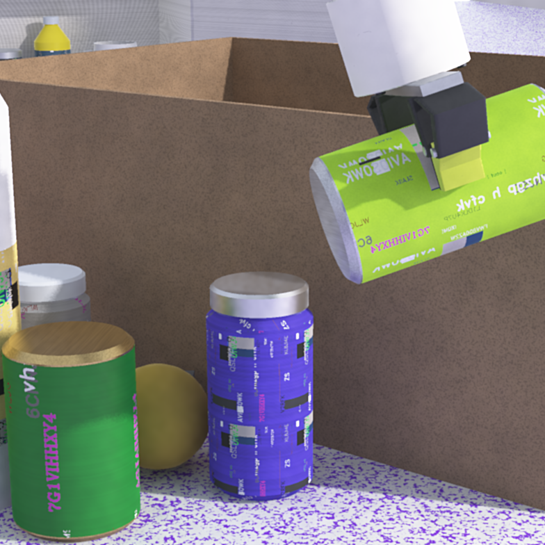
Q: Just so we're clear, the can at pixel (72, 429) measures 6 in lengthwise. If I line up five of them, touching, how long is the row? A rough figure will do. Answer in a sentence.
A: It works out to 30 in.
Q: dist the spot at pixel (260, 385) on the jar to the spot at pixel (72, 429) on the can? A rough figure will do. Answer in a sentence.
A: I get 5 in.
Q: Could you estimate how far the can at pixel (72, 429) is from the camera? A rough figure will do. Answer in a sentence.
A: The depth is 35 in.
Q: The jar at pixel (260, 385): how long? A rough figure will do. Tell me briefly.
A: 6 in.
